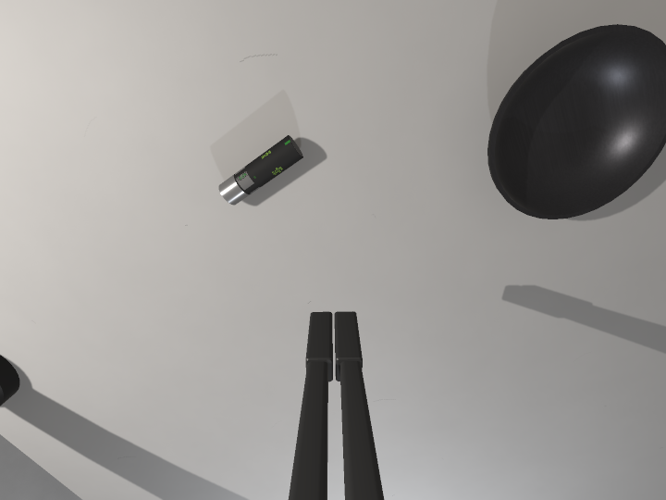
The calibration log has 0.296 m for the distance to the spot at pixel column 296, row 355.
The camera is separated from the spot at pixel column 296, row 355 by 0.296 m.
